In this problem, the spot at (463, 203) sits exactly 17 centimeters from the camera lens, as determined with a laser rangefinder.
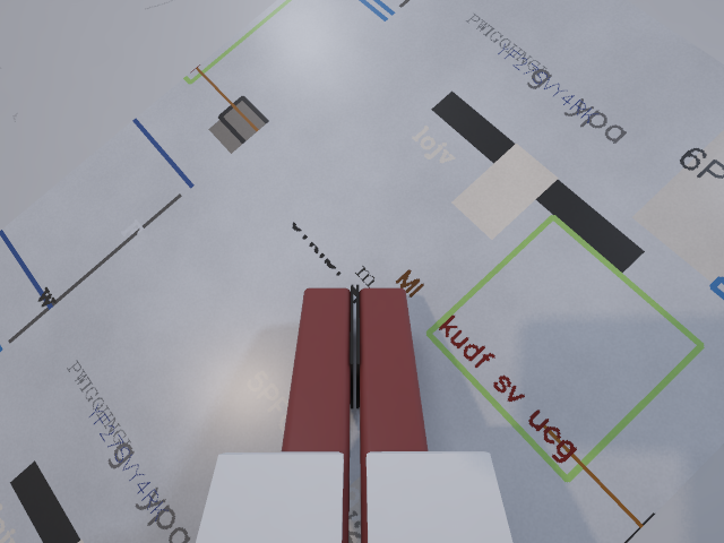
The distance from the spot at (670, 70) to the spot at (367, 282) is 14 centimeters.
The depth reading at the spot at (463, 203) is 17 centimeters.
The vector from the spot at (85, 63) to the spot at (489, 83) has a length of 19 centimeters.
